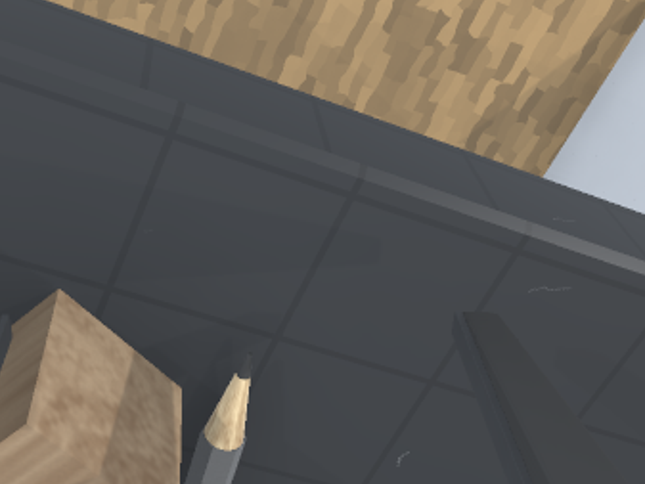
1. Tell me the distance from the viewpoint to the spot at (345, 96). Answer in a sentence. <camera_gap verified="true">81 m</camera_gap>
Roughly 81.3cm. The 81 m figure must have the wrong number or unit.
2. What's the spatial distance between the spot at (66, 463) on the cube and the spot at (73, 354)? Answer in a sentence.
My estimate is 2.2cm.
